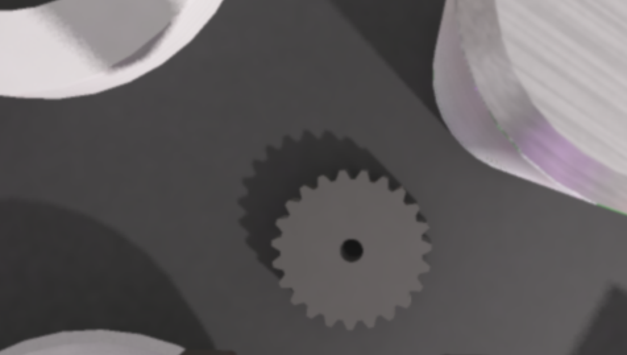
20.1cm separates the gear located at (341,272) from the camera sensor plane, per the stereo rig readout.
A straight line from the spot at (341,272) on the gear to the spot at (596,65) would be 12.6cm long.
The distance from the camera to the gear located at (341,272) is 20.1cm.
